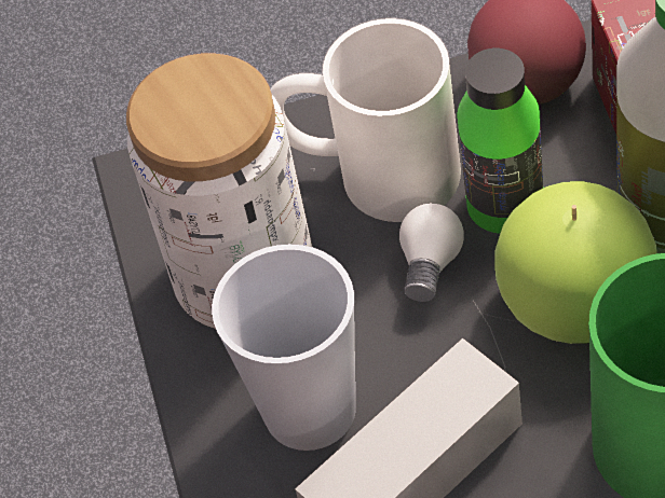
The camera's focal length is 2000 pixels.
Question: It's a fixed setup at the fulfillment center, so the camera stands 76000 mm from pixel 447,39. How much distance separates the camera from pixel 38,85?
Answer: around 2394 mm

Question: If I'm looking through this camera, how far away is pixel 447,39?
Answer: 76000 mm can't be right. It looks like about 2363 mm.

